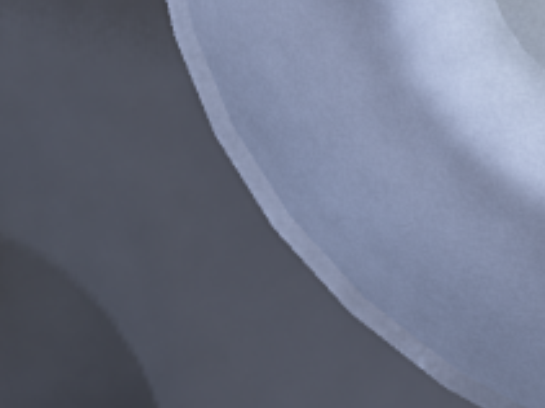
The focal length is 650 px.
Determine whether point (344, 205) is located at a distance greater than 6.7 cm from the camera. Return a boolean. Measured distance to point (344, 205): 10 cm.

True

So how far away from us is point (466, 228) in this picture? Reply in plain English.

Depth: 11.2 cm.

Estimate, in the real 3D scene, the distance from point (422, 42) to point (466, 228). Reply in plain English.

I get 3.6 cm.

